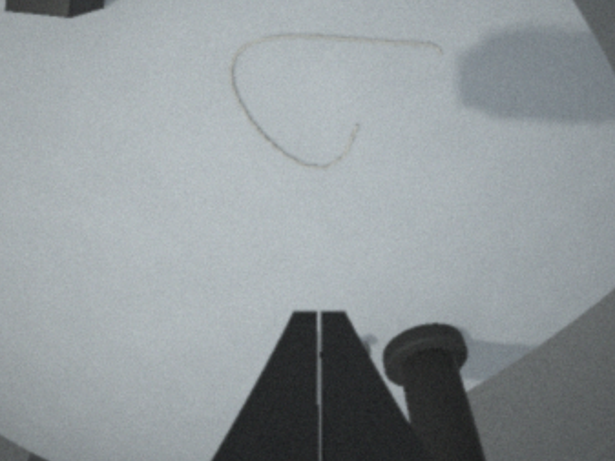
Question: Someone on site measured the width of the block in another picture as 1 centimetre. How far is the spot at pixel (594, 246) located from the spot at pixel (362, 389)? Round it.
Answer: 39 centimetres

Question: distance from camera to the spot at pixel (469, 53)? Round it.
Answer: 26 centimetres

